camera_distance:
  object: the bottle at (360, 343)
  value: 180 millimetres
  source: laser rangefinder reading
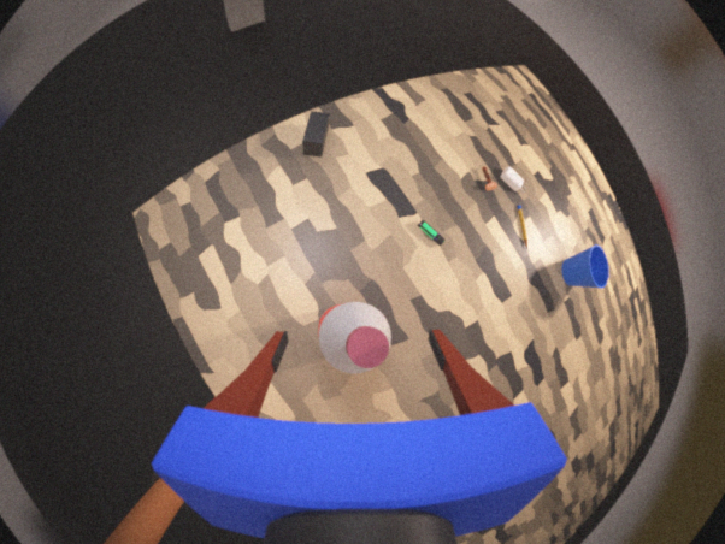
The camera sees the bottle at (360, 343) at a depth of 180 millimetres.
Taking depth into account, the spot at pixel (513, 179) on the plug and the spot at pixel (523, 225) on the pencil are 93 millimetres apart.
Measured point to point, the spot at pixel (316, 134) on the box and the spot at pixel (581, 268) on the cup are 553 millimetres apart.
